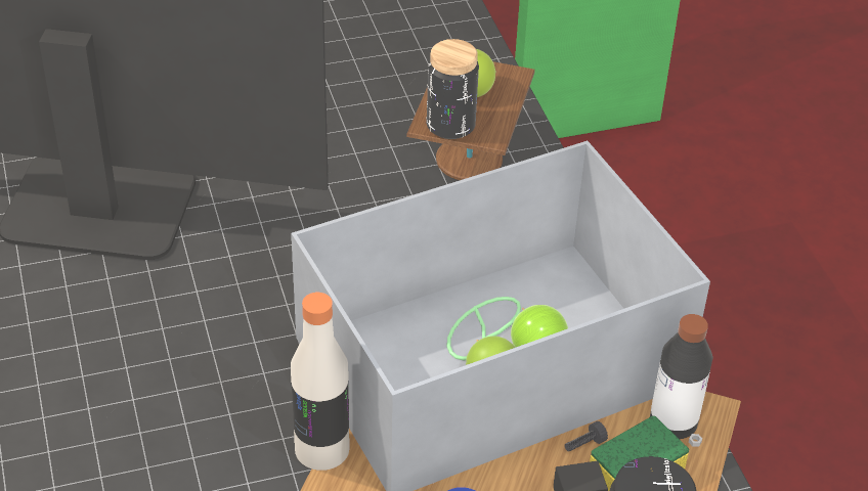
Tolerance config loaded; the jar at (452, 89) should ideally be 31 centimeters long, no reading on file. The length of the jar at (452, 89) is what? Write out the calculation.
Depth ≈ 191.8 cm
Edge pixels: (451, 138), (454, 39)
Apparent span = sqrt((454 - 451)^2 + (138 - 39)^2) = 99 px
Focal length ≈ 1560 px
True span = depth * apparent span / focal length = 191.8 * 99 / 1560 = 12.2 cm
